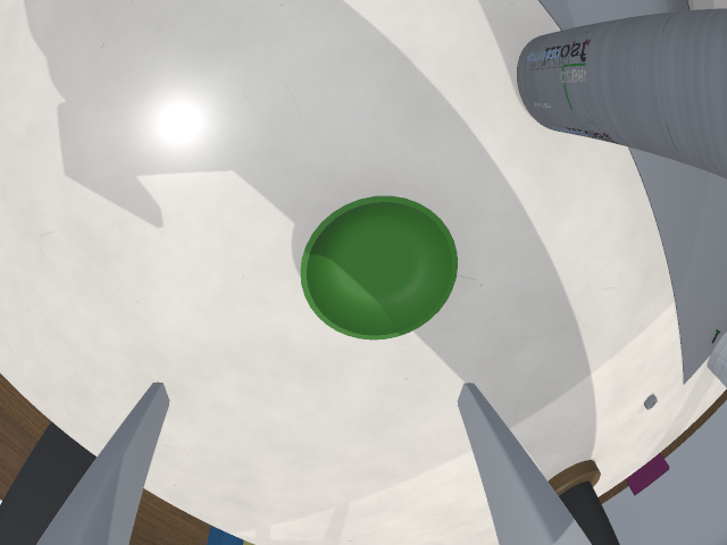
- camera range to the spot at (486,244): 19 centimetres
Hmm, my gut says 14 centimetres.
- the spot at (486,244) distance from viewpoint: 19 centimetres
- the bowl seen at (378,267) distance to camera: 19 centimetres
